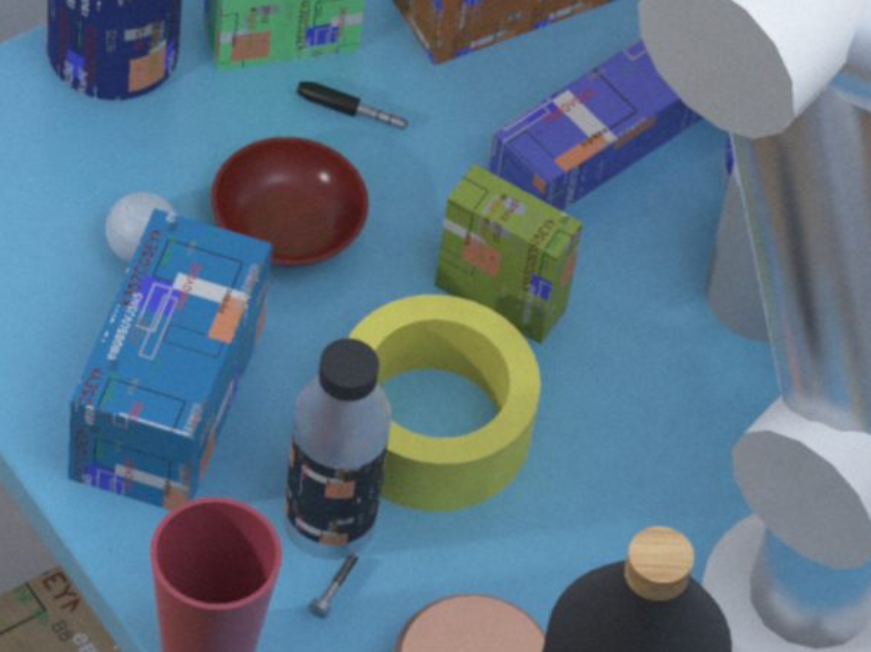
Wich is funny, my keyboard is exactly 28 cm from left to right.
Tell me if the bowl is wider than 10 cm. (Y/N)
N

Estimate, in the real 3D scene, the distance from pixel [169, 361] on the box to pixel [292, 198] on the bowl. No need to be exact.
19 cm

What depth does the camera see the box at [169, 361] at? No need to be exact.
233 cm

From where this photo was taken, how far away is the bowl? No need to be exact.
248 cm

